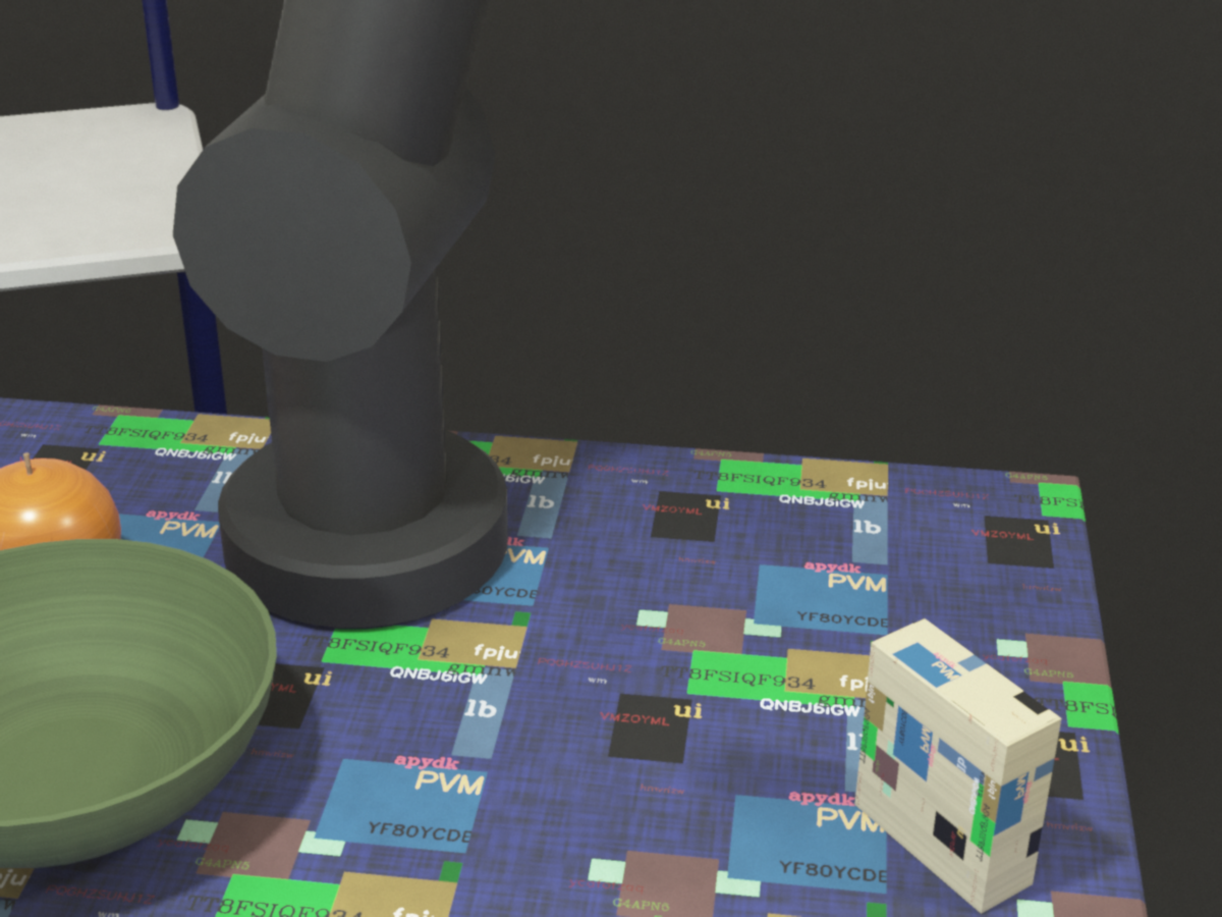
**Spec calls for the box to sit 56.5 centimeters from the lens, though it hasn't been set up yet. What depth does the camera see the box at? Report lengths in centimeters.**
approx. 68.3 centimeters

